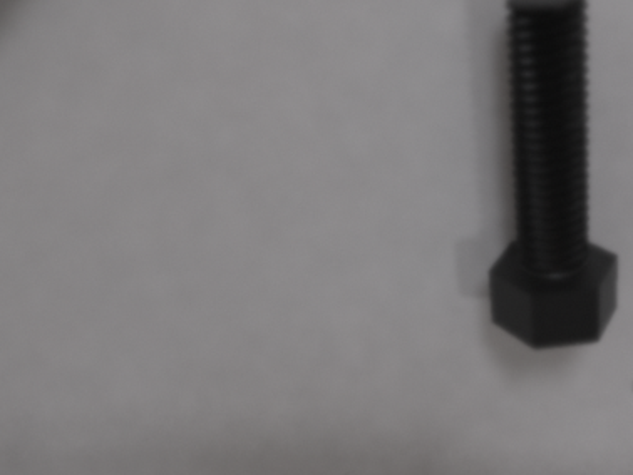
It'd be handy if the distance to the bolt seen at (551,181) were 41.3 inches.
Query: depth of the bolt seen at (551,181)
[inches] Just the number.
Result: 2.8
